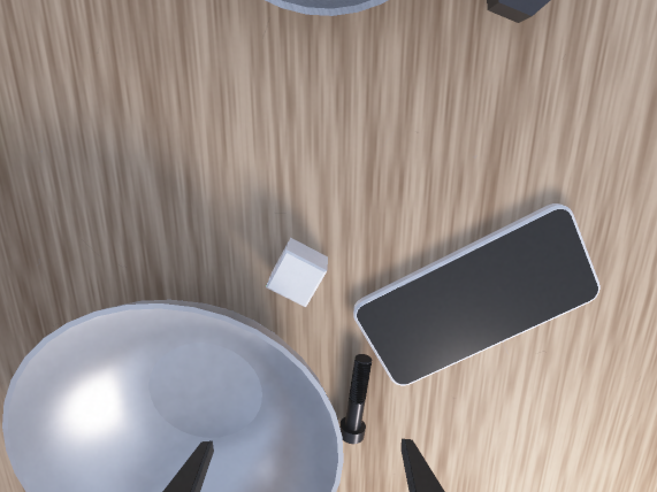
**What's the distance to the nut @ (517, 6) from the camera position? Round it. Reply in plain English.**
Close to 21 centimetres.

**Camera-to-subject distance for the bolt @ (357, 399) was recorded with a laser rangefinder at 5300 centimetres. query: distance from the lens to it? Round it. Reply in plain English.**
I think there's been a mix-up: it looks like 28 centimetres, not 5300 centimetres.

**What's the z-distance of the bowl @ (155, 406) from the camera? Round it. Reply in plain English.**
Somewhere near 30 centimetres.

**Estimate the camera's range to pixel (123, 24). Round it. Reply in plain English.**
Approximately 23 centimetres.

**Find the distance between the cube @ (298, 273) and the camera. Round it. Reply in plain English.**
24 centimetres from the camera.

